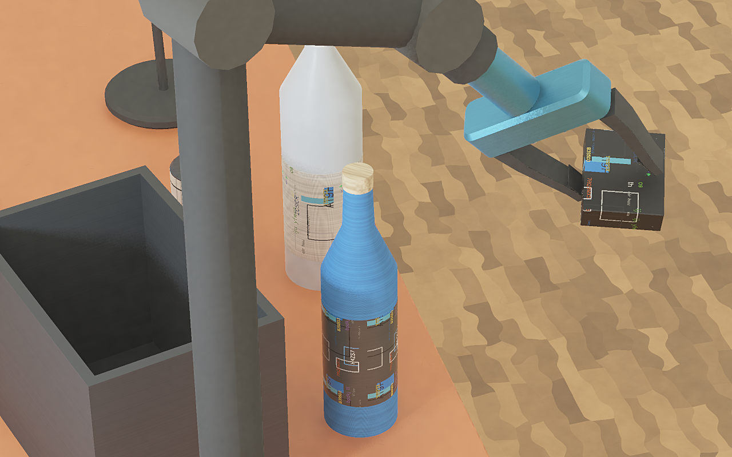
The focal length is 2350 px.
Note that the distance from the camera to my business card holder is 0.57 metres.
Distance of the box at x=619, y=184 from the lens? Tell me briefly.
The depth of the box at x=619, y=184 is 2.15 metres.

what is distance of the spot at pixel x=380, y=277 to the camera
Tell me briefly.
The z-distance from the camera to the spot at pixel x=380, y=277 is 2.29 metres.

